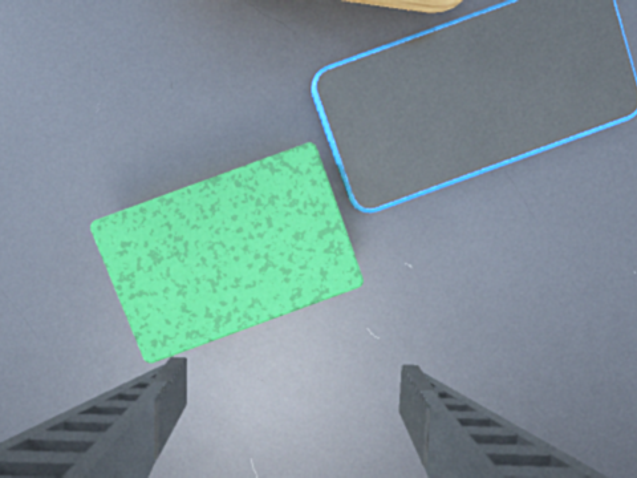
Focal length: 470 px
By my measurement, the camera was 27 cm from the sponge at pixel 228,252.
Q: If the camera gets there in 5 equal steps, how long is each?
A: 5.4 cm
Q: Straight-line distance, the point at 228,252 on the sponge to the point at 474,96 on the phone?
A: 19.1 cm
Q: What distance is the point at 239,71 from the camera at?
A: 31.2 cm
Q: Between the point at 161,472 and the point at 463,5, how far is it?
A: 38.8 cm
